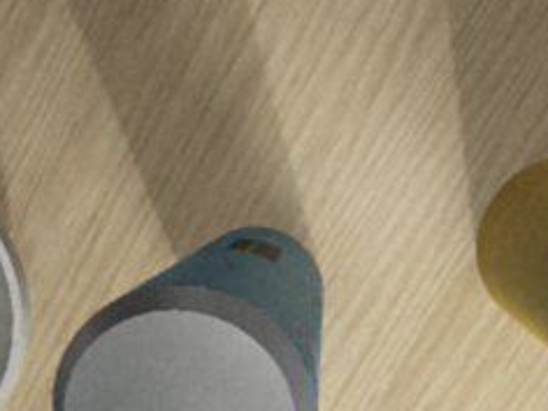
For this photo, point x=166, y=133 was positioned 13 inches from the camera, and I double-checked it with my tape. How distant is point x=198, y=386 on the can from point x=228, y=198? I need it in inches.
7.2 inches
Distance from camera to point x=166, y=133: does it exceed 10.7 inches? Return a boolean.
True
